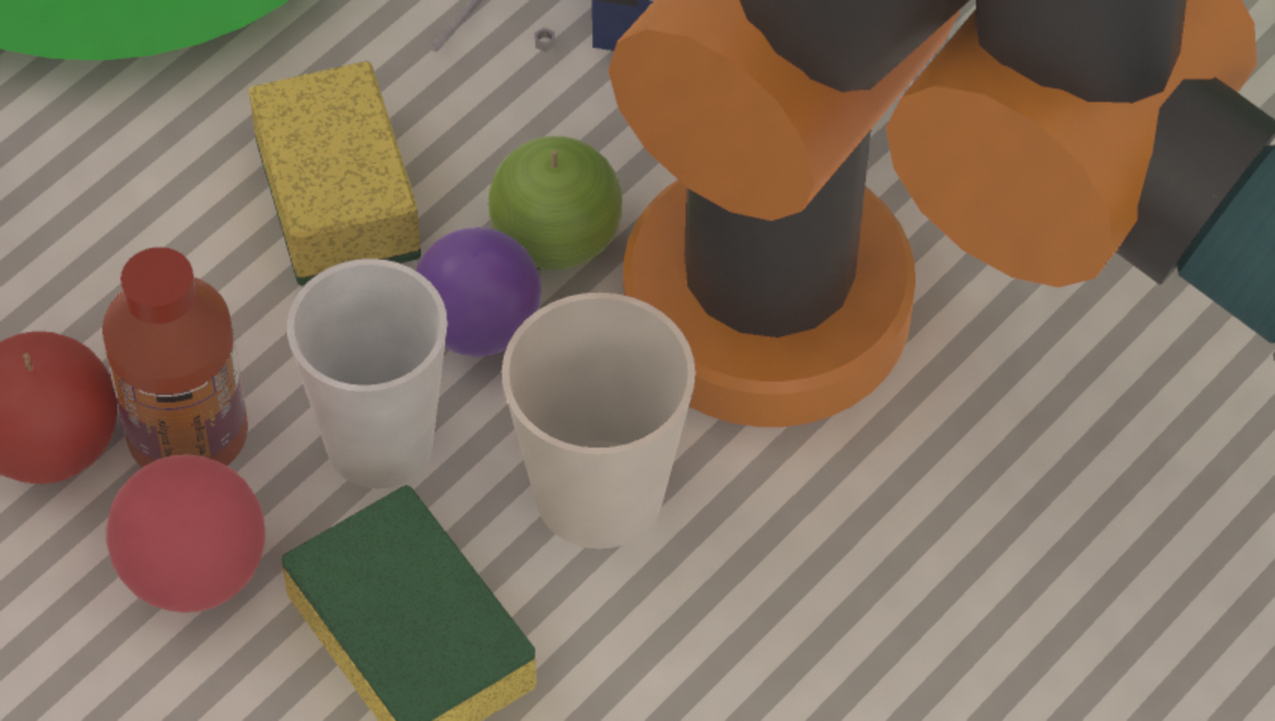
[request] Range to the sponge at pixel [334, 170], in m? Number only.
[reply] 1.52
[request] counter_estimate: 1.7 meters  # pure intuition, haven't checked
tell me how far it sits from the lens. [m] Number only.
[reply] 1.52
